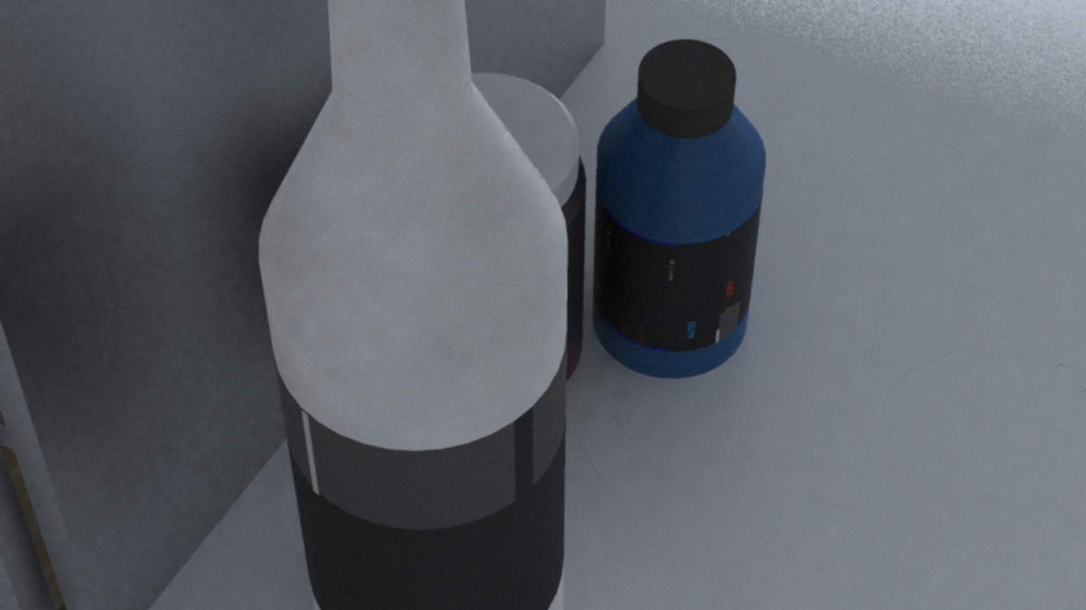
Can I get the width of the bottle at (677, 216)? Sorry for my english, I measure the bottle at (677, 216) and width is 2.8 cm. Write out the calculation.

True span ~ 2.8 cm, as given
There's nothing to calculate: the width is 2.8 cm.
